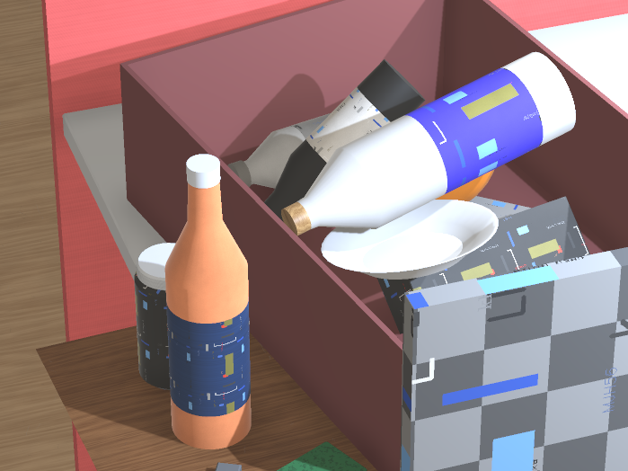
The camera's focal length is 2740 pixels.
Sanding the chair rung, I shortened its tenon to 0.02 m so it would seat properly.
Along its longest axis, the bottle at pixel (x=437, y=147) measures 0.32 m.
